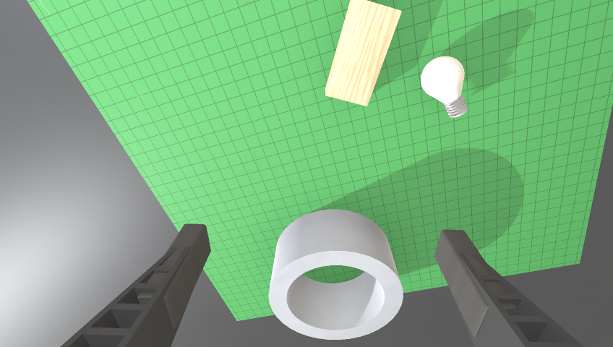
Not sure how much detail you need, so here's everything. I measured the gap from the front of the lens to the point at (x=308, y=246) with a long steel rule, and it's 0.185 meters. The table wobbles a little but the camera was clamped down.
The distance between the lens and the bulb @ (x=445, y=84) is 0.148 meters.
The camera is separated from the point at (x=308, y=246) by 0.185 meters.
